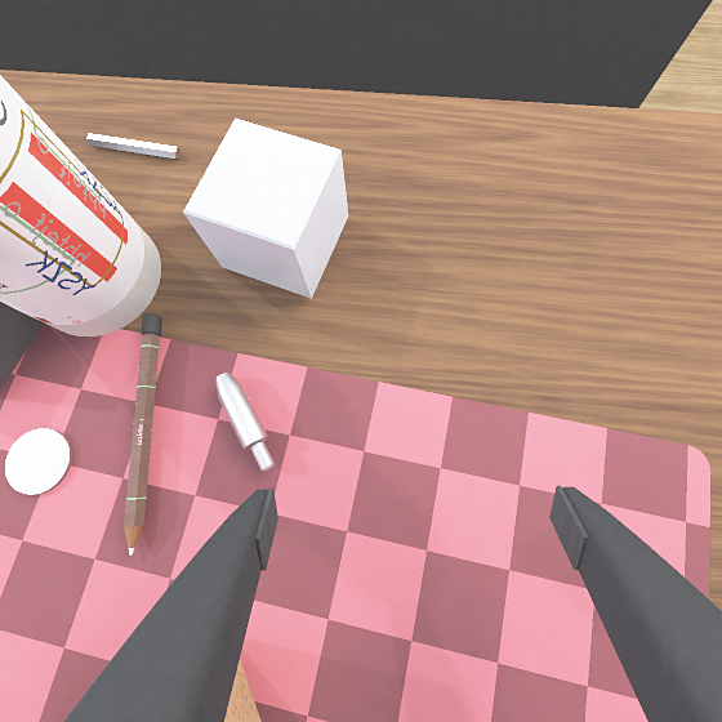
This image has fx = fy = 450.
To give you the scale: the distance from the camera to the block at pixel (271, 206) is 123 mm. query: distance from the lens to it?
Depth: 123 mm.

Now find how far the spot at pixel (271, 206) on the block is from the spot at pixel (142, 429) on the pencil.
I get 77 mm.

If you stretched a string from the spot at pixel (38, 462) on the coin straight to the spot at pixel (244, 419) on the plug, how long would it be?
Straight line: 67 mm.

